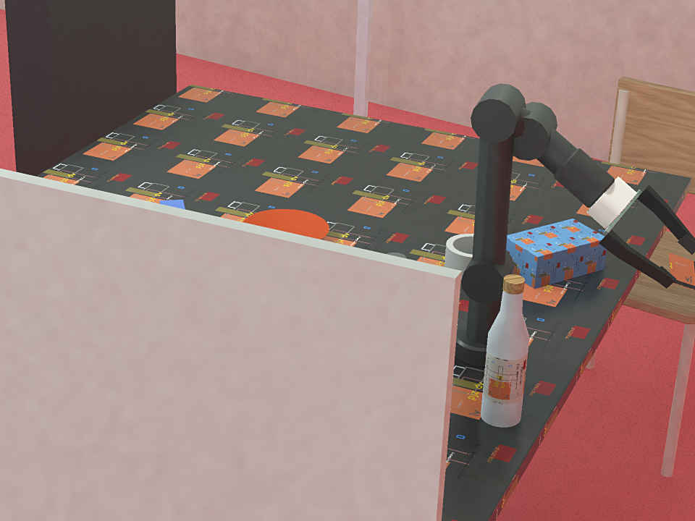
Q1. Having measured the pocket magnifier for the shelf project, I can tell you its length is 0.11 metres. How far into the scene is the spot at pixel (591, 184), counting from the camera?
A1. 2.16 metres

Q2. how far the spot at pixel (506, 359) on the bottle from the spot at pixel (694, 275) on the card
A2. 0.32 metres

